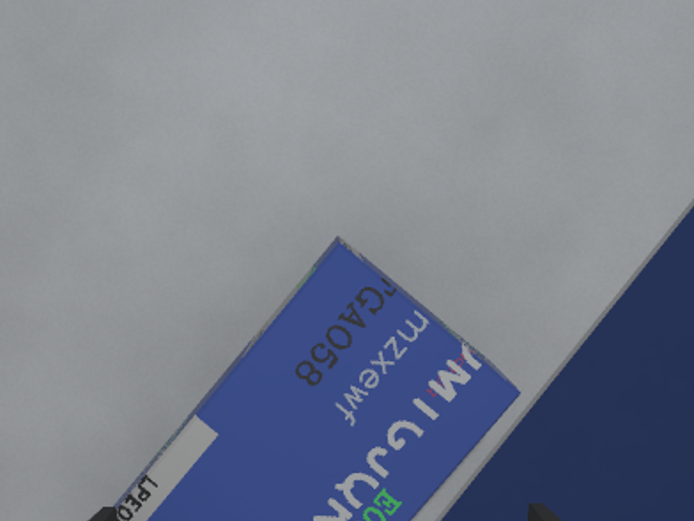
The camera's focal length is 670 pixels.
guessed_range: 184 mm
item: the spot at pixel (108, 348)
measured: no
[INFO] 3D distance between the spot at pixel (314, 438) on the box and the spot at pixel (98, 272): 72 mm
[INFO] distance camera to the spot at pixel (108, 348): 172 mm
